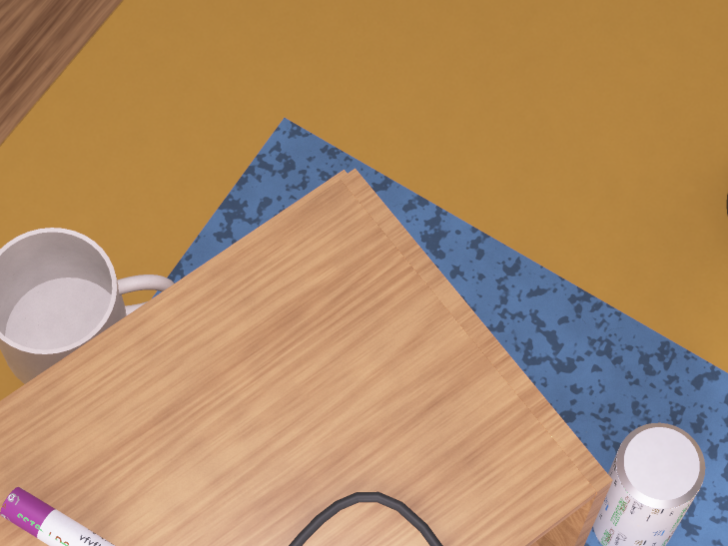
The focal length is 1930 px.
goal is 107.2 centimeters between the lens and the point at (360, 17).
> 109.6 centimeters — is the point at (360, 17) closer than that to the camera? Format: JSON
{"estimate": false}
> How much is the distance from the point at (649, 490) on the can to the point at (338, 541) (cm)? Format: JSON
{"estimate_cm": 20.2}
